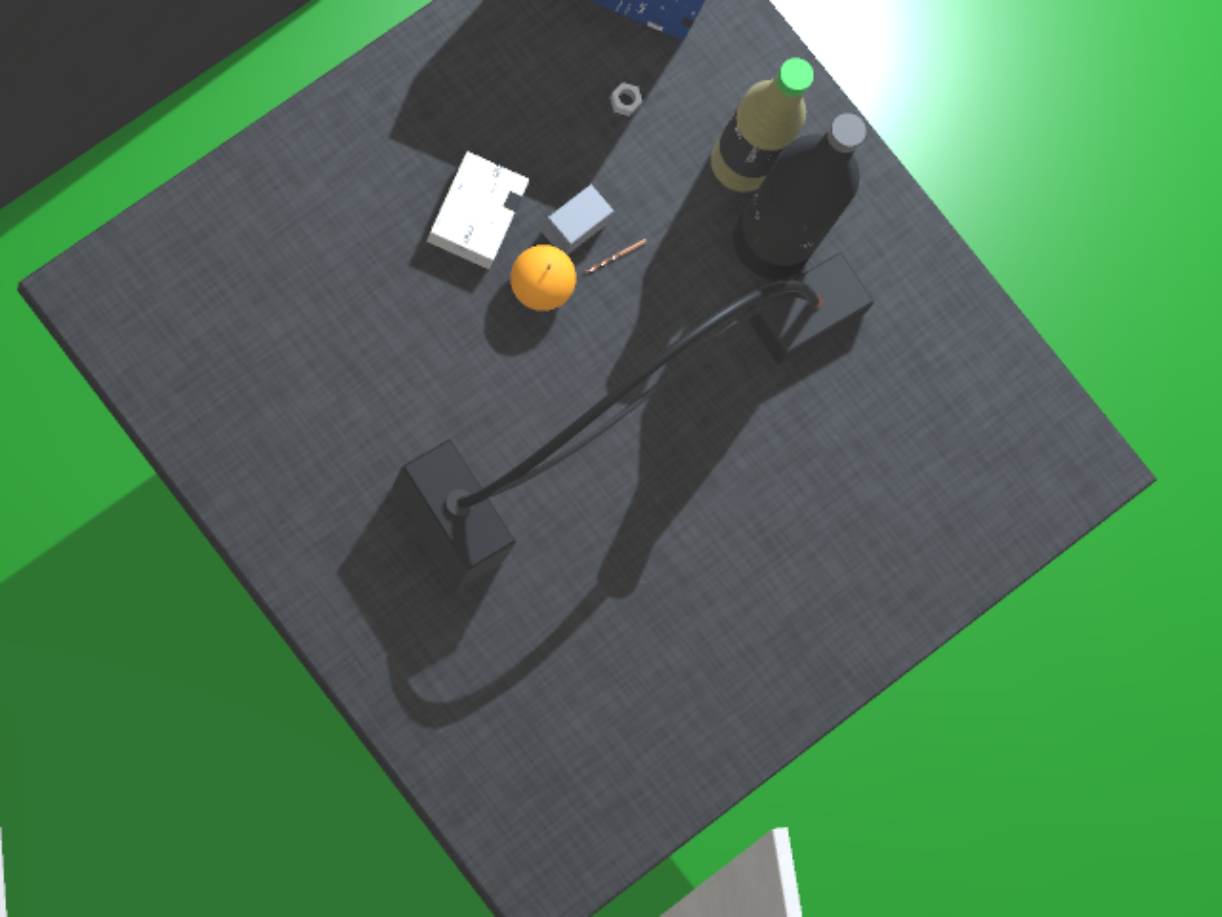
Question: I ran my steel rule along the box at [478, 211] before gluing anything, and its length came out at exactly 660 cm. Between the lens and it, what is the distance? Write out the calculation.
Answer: 660 cm can't be right, so I'll go by the picture.
Real span ≈ 9.4 cm
Opposite edges: (457, 255), (497, 166)
Span in the image = sqrt((497 - 457)^2 + (255 - 166)^2) = 98 px
Focal length ≈ 3810 px
Depth = focal length * real span / span in the image = 3810 * 9.4 / 98 = 365.4 cm
